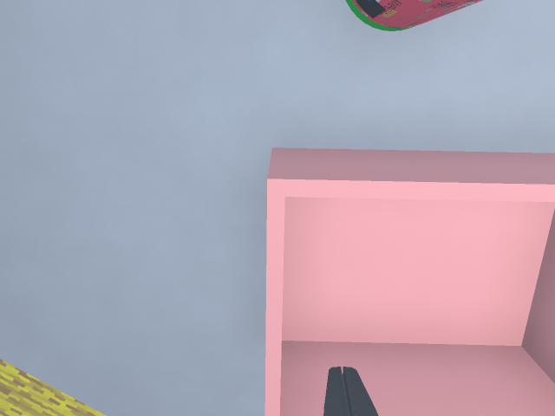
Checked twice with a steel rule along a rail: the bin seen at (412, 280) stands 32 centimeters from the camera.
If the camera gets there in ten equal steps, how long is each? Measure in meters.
0.032 meters

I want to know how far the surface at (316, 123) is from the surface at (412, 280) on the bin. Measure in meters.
roughly 0.146 meters

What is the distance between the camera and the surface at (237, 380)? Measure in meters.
roughly 0.357 meters

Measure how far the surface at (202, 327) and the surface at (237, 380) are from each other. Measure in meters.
roughly 0.062 meters

